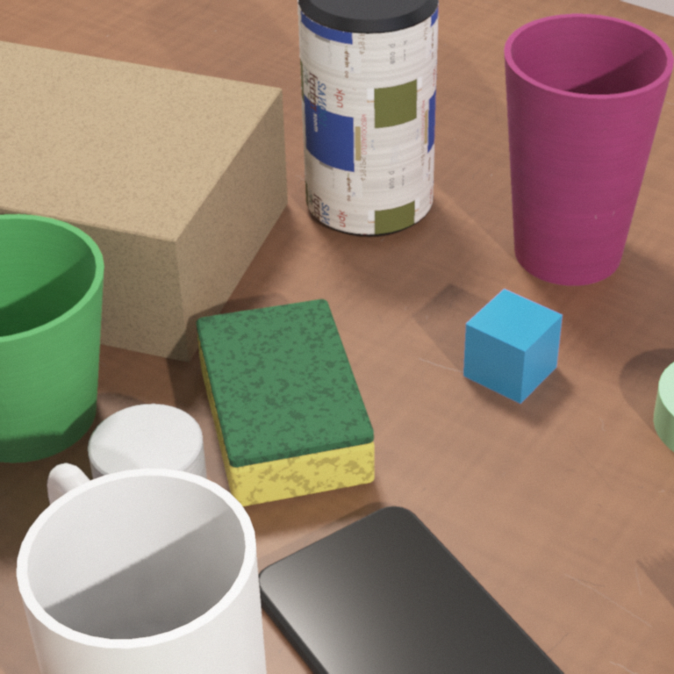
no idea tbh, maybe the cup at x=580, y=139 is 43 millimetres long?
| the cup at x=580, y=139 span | 128 millimetres |
